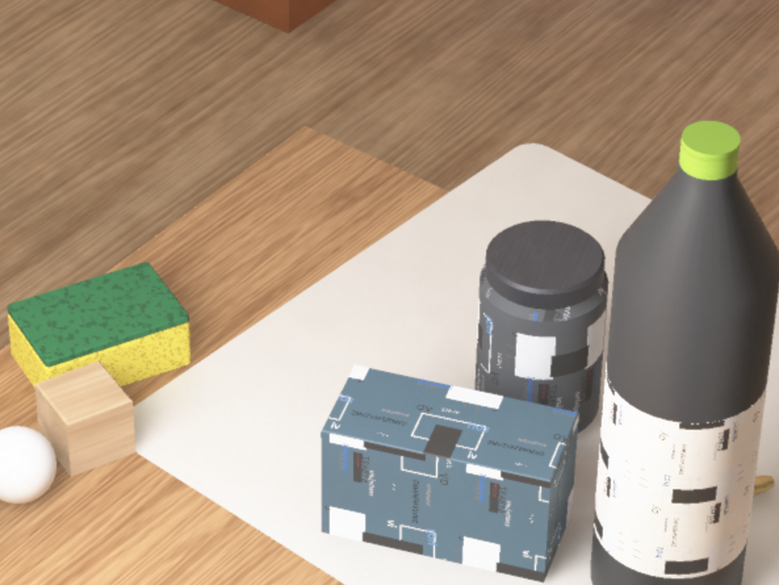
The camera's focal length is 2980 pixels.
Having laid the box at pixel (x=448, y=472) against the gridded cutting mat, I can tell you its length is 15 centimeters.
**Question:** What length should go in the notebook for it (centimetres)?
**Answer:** 15 centimeters

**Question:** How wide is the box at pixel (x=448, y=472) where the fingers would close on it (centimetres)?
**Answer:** about 10 centimeters

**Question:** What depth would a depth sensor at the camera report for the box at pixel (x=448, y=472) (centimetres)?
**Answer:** about 170 centimeters

